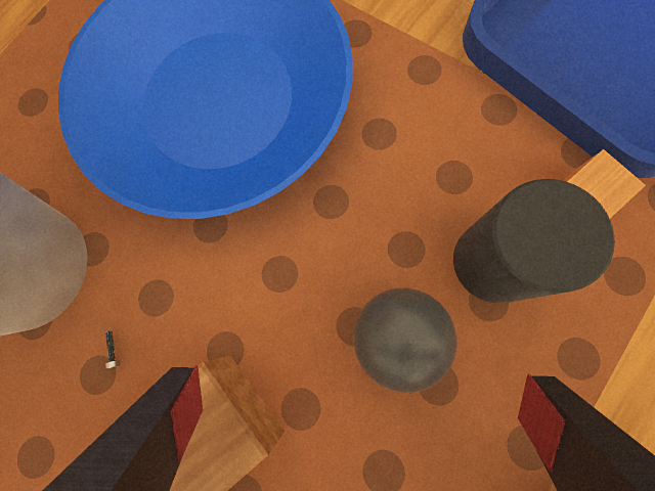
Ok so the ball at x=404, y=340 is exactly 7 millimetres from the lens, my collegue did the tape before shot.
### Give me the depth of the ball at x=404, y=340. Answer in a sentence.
Roughly 130 millimetres. The 7 millimetres figure must have the wrong number or unit.

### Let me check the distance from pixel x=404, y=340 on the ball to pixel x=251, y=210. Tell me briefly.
Somewhere around 99 millimetres.

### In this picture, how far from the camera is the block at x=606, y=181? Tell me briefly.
155 millimetres or so.

